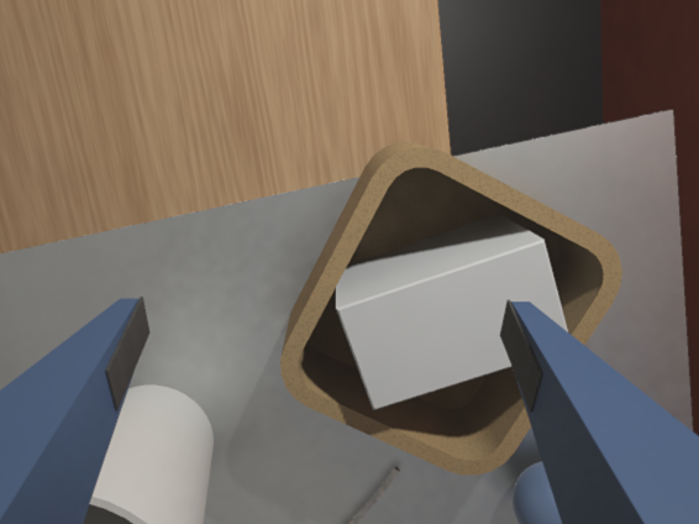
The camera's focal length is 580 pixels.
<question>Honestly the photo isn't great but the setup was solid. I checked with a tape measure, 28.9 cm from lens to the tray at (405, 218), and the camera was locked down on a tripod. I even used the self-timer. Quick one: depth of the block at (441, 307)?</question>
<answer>23.4 cm</answer>
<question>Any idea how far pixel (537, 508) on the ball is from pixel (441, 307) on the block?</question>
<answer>13.4 cm</answer>
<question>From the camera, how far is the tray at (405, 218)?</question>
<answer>28.9 cm</answer>
